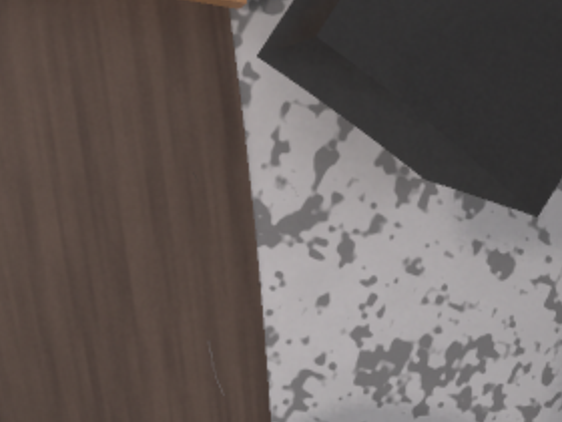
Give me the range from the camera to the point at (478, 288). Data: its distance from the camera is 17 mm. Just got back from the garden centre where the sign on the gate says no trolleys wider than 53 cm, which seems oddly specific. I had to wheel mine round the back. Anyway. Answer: Roughly 17.2 cm. The 17 mm figure must have the wrong number or unit.
